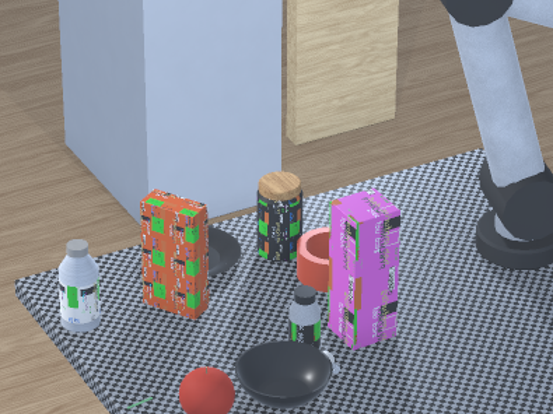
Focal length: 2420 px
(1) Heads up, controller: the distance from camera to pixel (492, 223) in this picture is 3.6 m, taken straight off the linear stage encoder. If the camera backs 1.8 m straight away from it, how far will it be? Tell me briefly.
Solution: It works out to 5.4 m.
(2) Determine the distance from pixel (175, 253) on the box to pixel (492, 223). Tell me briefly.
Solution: I get 0.51 m.
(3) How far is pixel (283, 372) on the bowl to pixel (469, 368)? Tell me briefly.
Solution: 0.26 m
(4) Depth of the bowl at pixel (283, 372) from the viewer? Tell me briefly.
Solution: 3.32 m.
